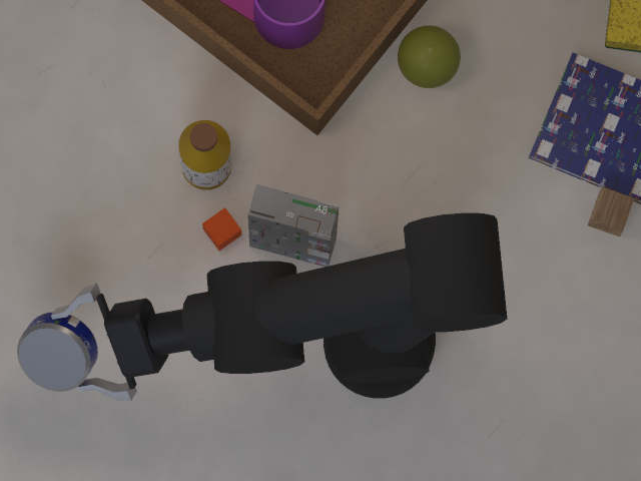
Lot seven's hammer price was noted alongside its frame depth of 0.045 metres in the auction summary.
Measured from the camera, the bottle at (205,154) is 3.74 metres away.
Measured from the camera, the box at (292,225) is 3.68 metres away.
